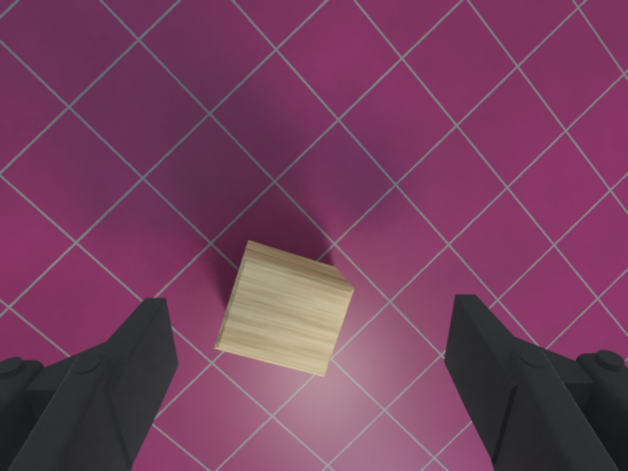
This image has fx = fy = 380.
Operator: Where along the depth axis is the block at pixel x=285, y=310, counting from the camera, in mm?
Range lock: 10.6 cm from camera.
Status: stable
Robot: No need to estimate: it's 106 mm.
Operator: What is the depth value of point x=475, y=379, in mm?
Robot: That's 75 mm.
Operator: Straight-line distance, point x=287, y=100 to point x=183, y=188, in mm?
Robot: Straight line: 47 mm.
